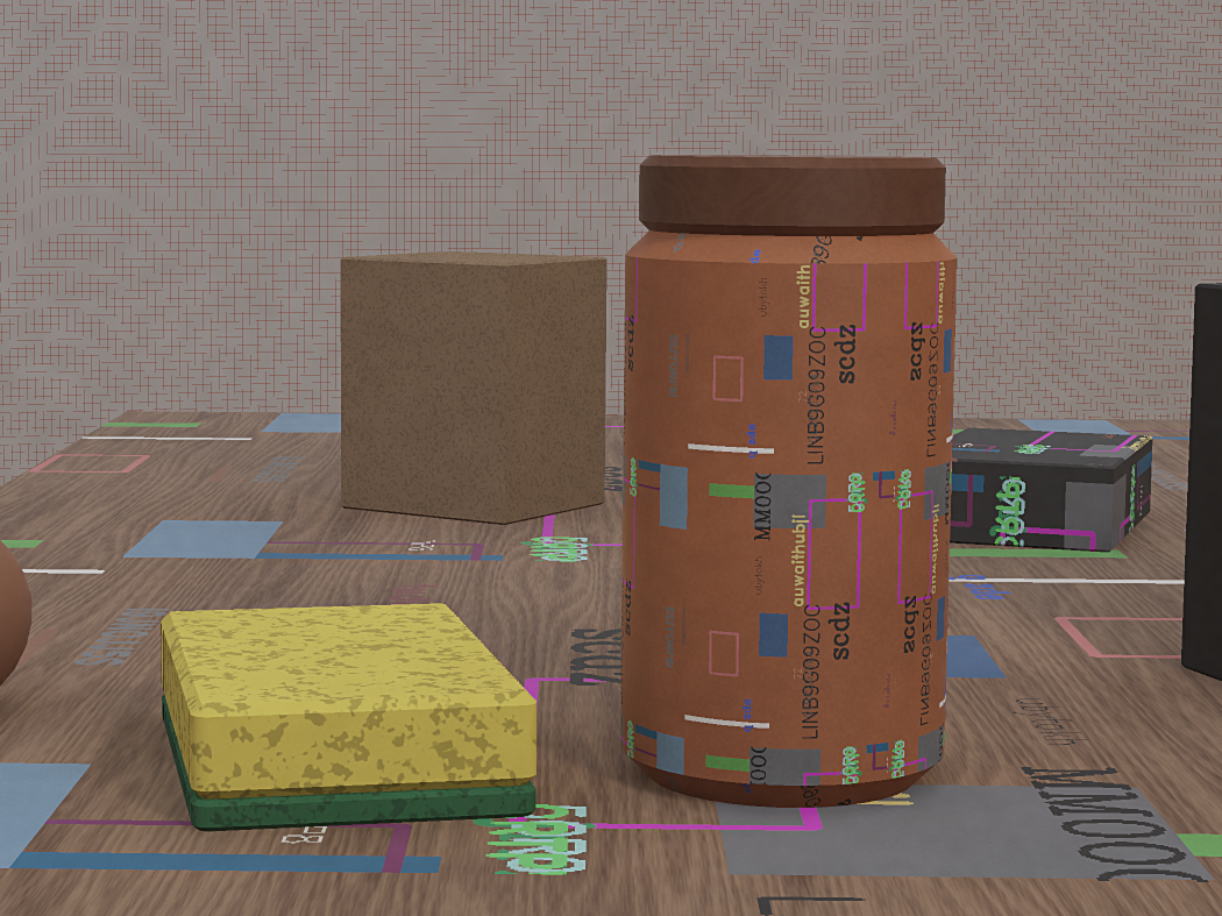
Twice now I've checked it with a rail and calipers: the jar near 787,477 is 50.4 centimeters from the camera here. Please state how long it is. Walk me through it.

Distance ≈ 50.4 cm (as stated)
Endpoints: (783, 807), (792, 155)
Span in pixels = √((792 − 783)² + (807 − 155)²) = 652 px
Focal length ≈ 2620 px
Physical span = distance × span in pixels / focal length = 50.4 × 652 / 2620 = 12.5 cm
